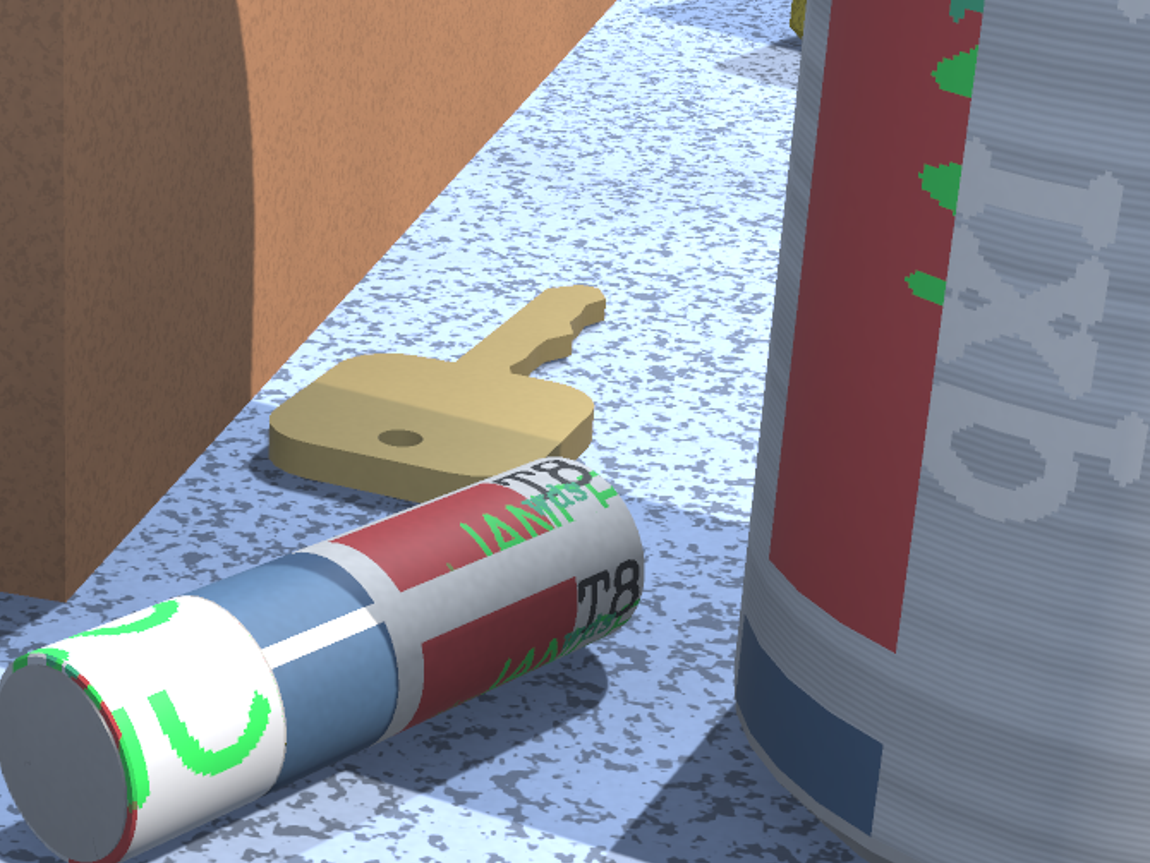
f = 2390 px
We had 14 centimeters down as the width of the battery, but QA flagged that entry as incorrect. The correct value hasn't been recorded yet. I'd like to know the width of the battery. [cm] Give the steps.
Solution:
Distance from the camera: about 15.9 cm
Opposite edges: (277, 558), (364, 749)
Size in pixels = sqrt((364 - 277)^2 + (749 - 558)^2) = 210 px
Actual size = distance from the camera * size in pixels / focal length = 15.9 * 210 / 2390 = 1.4 cm
